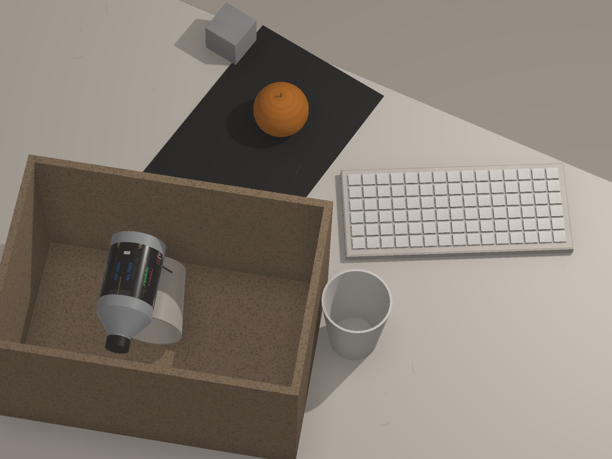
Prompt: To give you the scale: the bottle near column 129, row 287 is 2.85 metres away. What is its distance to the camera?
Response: No need to estimate: it's 2.85 metres.

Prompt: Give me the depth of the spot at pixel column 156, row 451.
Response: Depth: 2.92 metres.

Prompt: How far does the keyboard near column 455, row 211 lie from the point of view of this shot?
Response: The depth is 3.09 metres.

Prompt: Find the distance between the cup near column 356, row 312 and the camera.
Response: It's 3.01 metres away.

